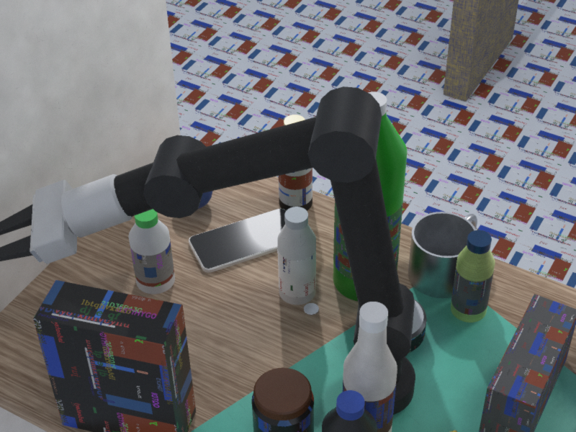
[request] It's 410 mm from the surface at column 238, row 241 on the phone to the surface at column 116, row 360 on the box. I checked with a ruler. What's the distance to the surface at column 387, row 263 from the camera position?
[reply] 1218 mm
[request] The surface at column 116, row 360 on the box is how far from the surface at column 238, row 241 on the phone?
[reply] 410 mm
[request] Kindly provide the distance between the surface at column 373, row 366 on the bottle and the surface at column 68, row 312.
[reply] 365 mm
